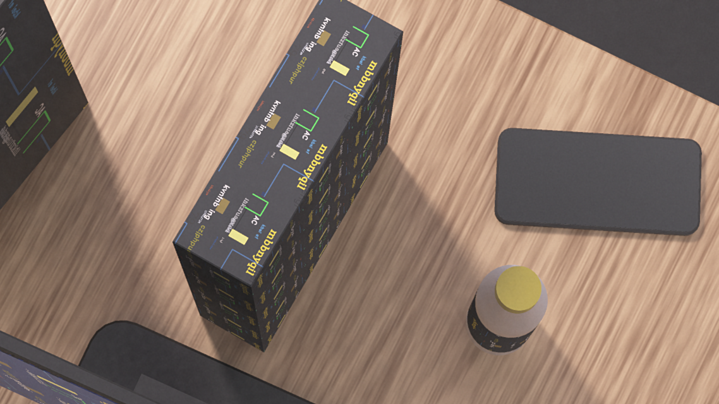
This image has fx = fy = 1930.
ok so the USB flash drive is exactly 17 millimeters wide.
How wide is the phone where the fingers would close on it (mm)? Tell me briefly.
Roughly 73 millimeters.
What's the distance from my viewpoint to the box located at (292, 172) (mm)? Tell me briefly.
It's 1156 millimeters away.
